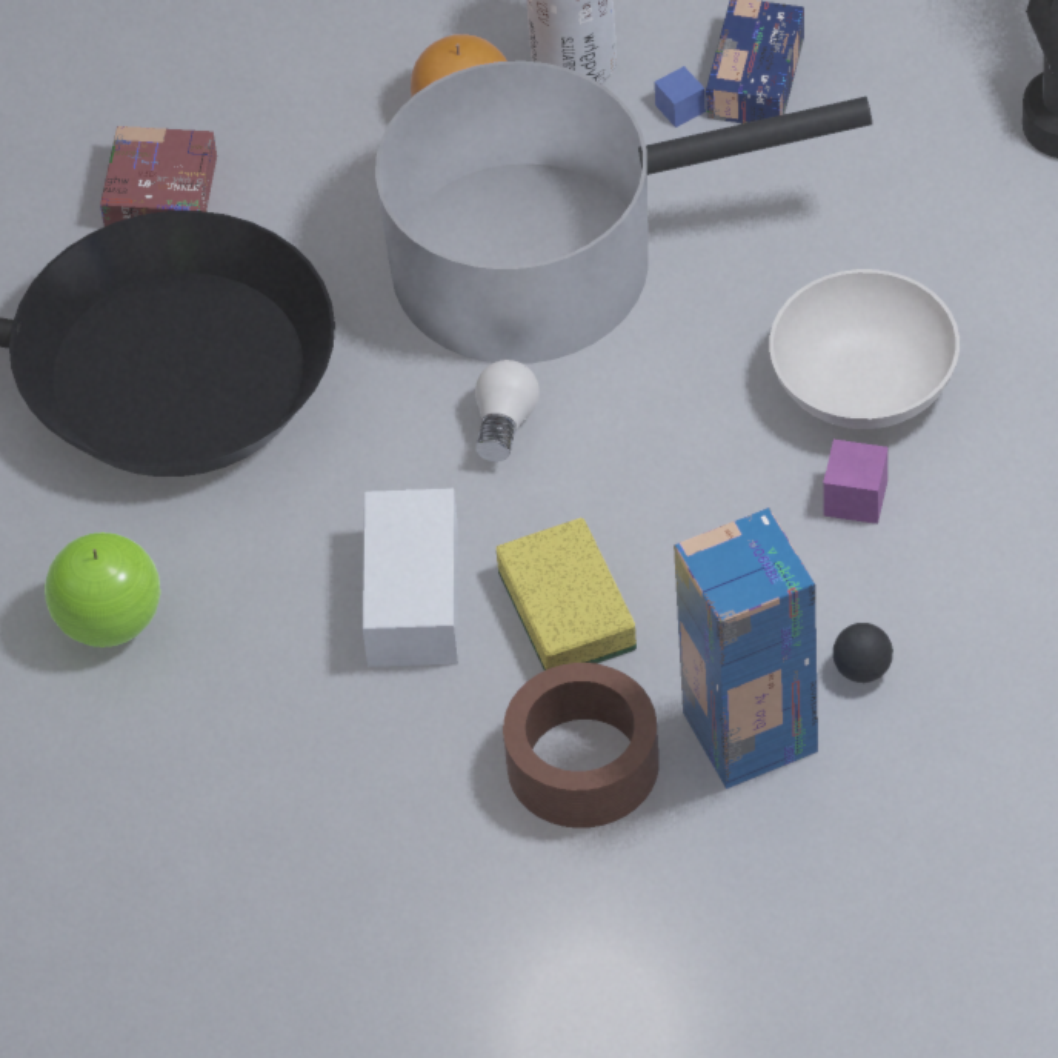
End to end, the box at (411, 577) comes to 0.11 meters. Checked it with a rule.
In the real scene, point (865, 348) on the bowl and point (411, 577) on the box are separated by 0.34 meters, point to point.
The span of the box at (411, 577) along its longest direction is 0.11 meters.
